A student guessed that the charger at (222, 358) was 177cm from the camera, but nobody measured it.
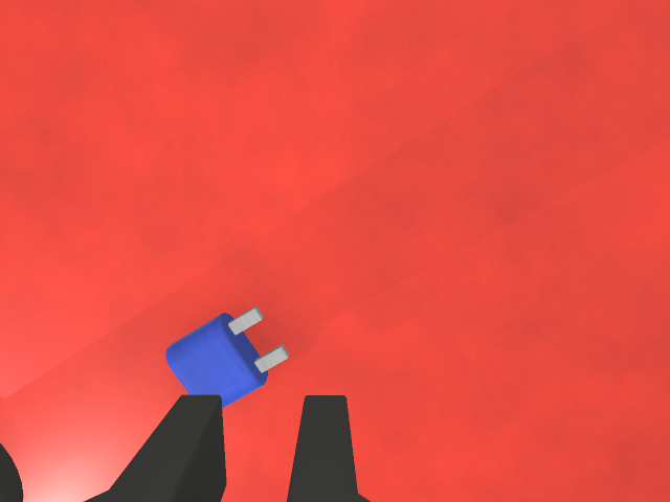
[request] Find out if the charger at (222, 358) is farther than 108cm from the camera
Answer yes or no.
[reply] No.
